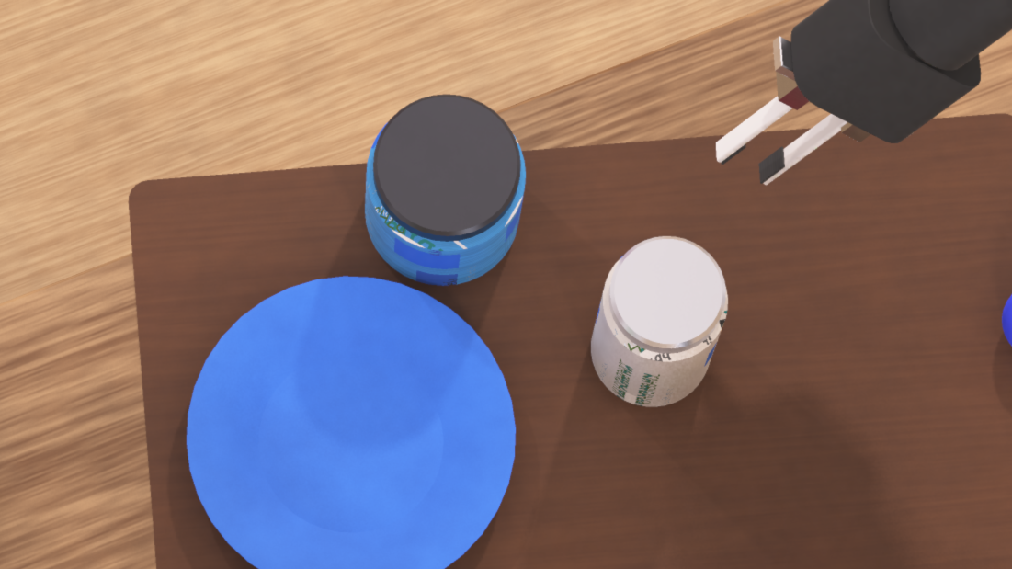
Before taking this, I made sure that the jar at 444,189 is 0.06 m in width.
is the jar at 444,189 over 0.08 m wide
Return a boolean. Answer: false
